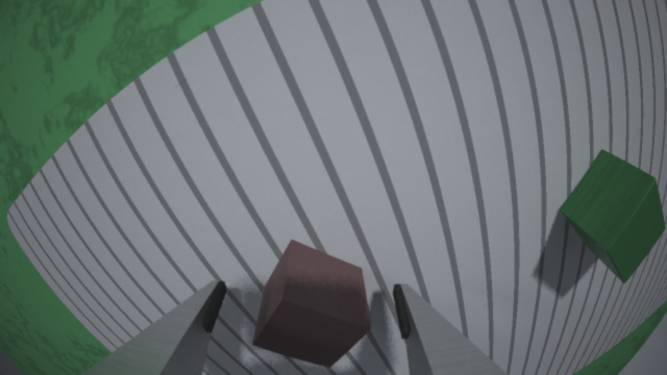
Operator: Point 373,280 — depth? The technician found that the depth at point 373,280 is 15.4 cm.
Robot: 15.4 cm
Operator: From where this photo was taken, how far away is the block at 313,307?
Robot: 10.8 cm
